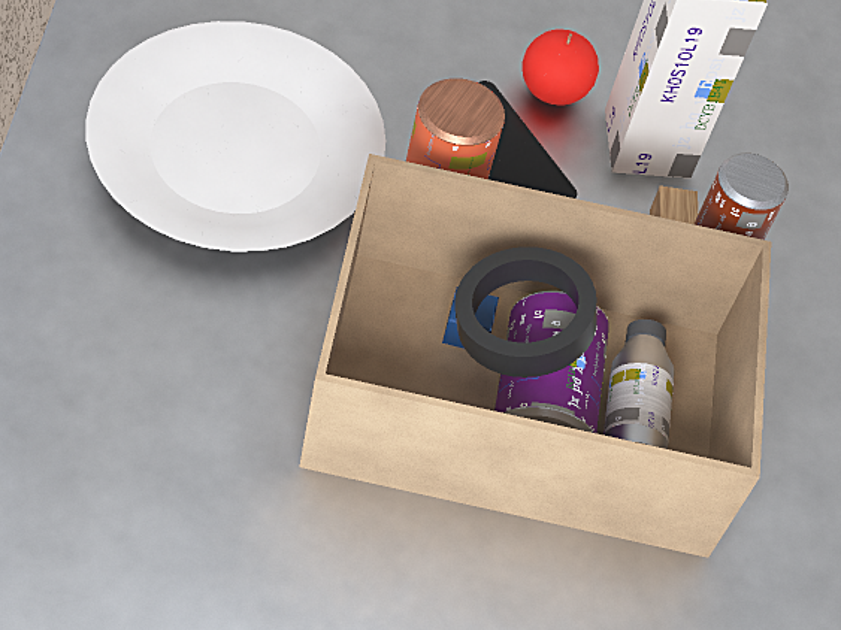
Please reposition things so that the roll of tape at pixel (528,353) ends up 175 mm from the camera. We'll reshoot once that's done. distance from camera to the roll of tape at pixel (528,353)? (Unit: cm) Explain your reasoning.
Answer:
True span: about 10.0 cm
Opposite edges: (456, 320), (597, 303)
Apparent span = sqrt((597 - 456)^2 + (320 - 303)^2) = 142 px
Focal length: about 1690 px
Depth = focal length * true span / apparent span = 1690 * 10.0 / 142 = 119.0 cm
